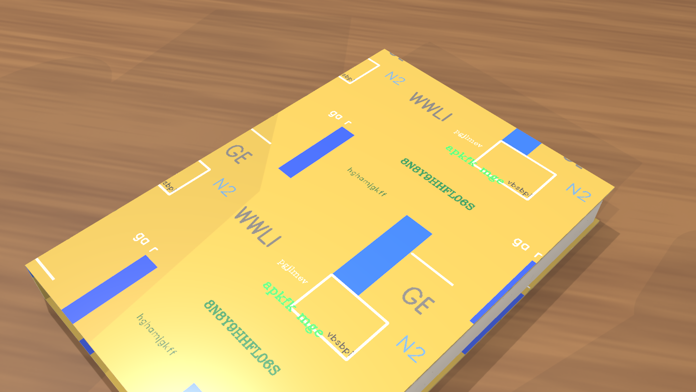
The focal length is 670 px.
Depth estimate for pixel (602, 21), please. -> 351 mm
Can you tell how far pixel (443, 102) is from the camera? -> 276 mm
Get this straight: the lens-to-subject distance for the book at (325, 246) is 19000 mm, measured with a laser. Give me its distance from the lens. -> 19000 mm can't be right. It looks like about 226 mm.
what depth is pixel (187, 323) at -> 206 mm
